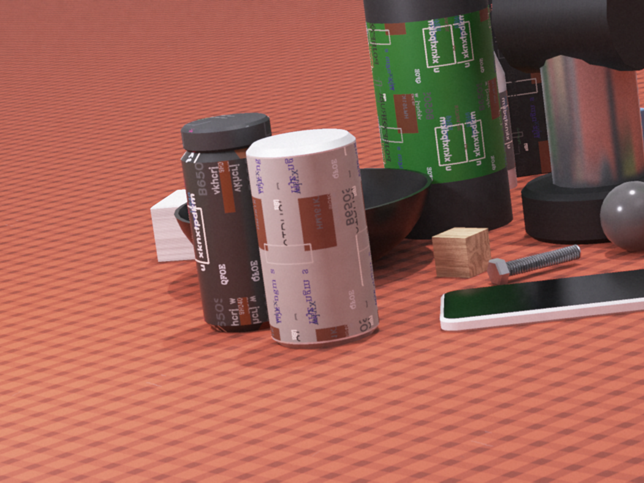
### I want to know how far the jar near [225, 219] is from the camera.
1.43 metres.

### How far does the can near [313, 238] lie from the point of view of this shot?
1.37 metres.

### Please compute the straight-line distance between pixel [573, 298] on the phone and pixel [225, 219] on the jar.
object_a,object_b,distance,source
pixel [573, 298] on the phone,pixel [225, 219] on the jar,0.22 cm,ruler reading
About 0.22 metres, going by the photo. Is 0.22 cm a typo?

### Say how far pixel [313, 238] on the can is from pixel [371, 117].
0.87 metres.

